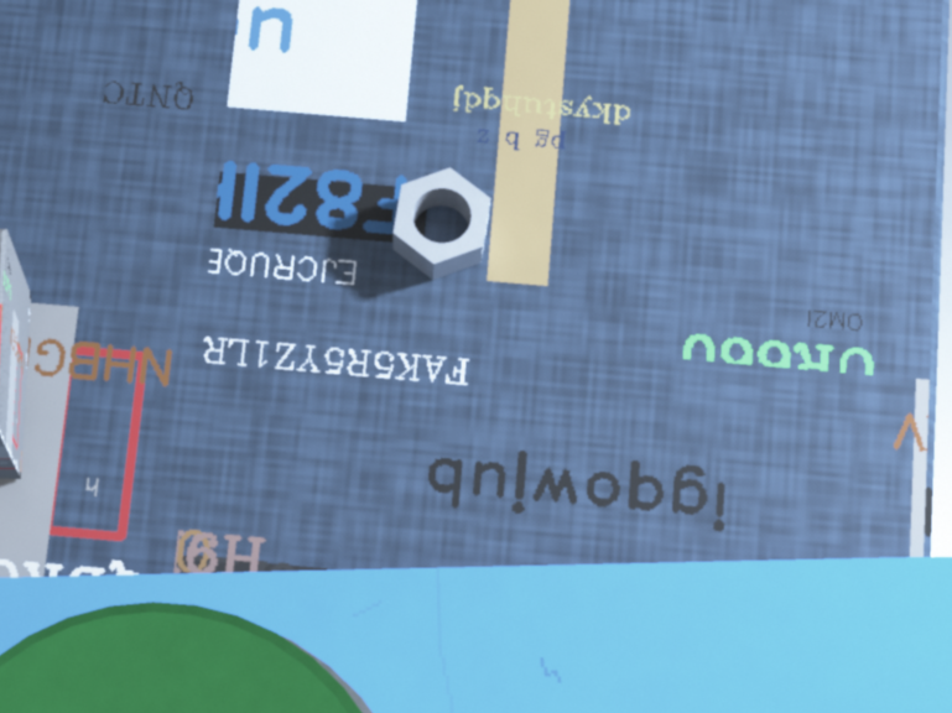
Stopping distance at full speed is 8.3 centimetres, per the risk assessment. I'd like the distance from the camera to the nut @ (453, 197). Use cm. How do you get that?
True span ~ 1.9 cm
Opposite edges: (396, 215), (485, 230)
Span in the image = sqrt((485 - 396)**2 + (230 - 215)**2) = 90 px
Focal length ~ 2690 px
Depth = focal length * true span / span in the image = 2690 * 1.9 / 90 = 56.8 cm
